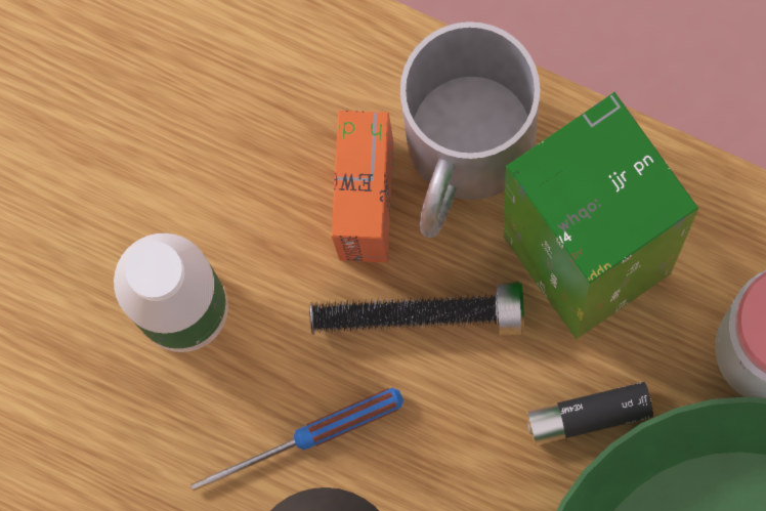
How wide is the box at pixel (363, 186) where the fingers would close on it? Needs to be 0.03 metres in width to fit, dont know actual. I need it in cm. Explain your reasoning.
Distance from the camera ≈ 139.4 cm
Endpoints: (334, 185), (390, 187)
Apparent size = √((390 − 334)² + (187 − 185)²) = 56 px
Focal length ≈ 2520 px
True size = distance from the camera × apparent size ÷ focal length = 139.4 × 56 ÷ 2520 = 3.1 cm
